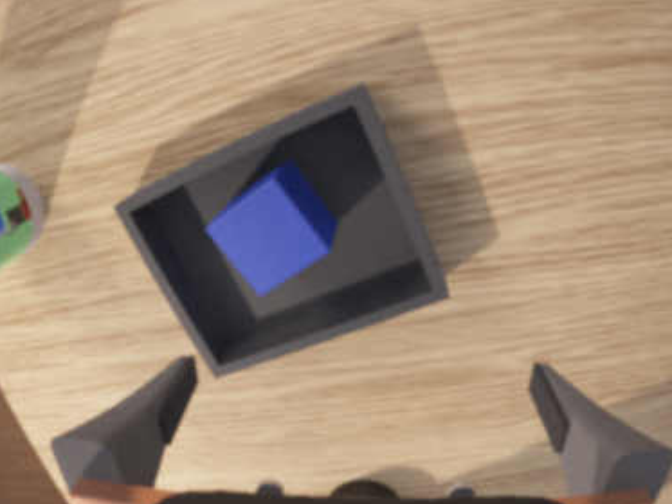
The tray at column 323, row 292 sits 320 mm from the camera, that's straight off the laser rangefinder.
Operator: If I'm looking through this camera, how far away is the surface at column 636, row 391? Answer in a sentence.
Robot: The surface at column 636, row 391 is at a depth of 332 mm.
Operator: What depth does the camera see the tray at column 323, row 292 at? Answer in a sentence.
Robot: Relative to the camera, the tray at column 323, row 292 sits at a depth of 320 mm.
